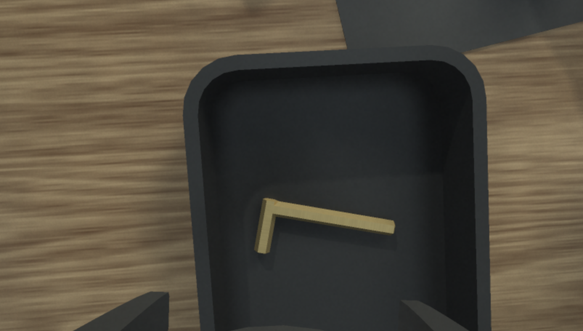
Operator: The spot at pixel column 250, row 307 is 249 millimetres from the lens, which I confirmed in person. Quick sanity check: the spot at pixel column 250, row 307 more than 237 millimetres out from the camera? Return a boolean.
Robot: True
